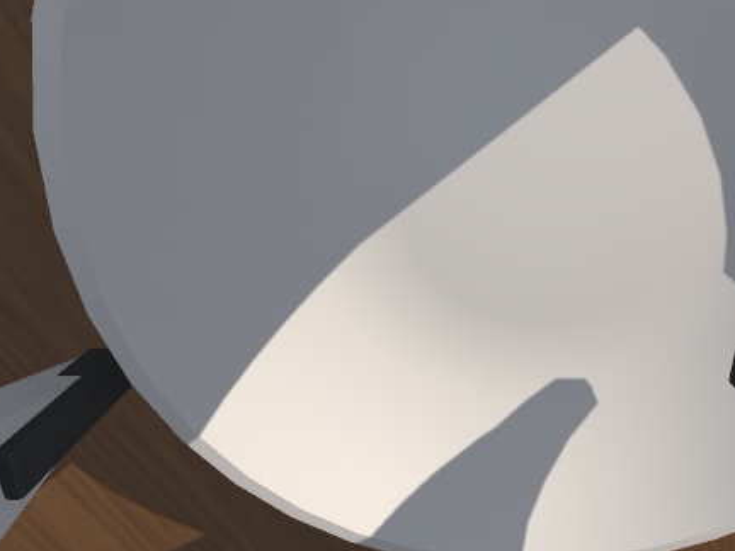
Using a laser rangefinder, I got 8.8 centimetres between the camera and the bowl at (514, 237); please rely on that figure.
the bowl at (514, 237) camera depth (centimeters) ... 8.8
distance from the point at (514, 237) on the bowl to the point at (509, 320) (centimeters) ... 1.6
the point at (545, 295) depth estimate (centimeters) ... 9.3
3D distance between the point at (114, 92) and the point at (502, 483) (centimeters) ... 8.5
